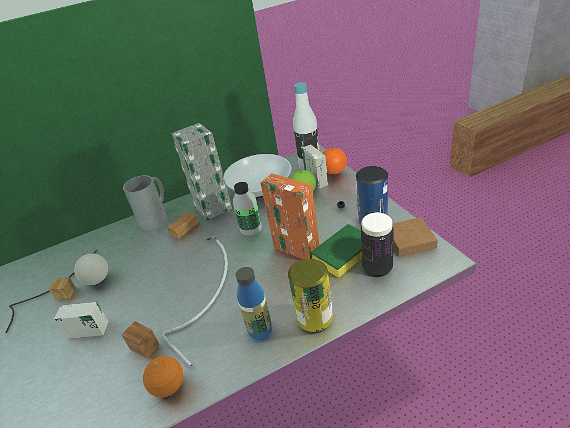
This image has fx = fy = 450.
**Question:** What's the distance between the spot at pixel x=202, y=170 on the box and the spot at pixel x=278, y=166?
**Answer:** 24.9 cm

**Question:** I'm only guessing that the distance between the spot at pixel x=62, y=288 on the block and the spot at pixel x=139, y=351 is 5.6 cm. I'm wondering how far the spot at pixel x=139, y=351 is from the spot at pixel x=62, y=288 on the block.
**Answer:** I get 25.8 cm.

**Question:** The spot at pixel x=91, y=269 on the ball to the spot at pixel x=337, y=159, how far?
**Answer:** Just about 62.2 cm.

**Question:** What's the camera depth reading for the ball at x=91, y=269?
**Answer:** Looks like 91.9 cm.

